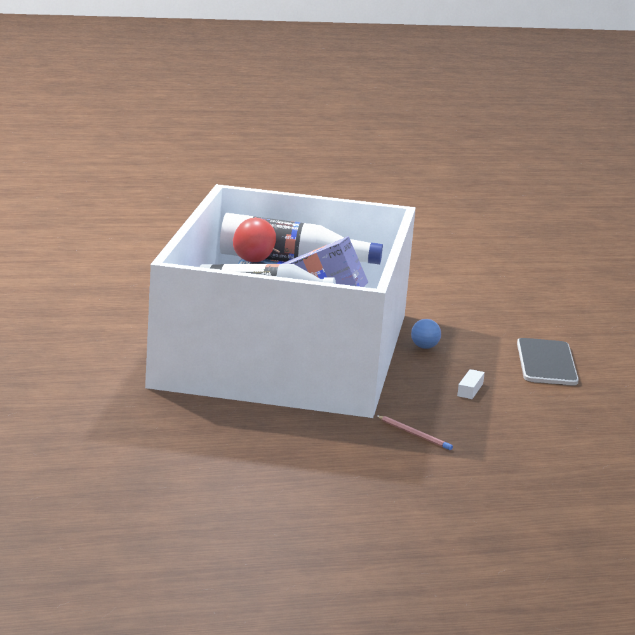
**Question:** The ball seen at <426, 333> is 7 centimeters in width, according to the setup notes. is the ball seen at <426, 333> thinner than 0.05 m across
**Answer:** no

